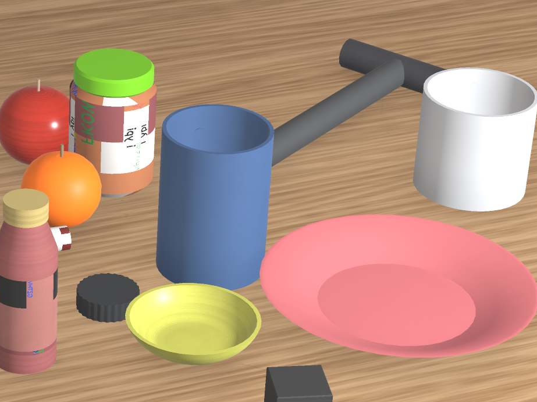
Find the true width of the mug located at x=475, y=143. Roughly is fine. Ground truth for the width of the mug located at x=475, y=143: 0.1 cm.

It looks closer to 0.1m, so I'd double-check that 0.1 cm.

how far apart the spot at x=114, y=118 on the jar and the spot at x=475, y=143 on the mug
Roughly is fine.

About 0.3m.

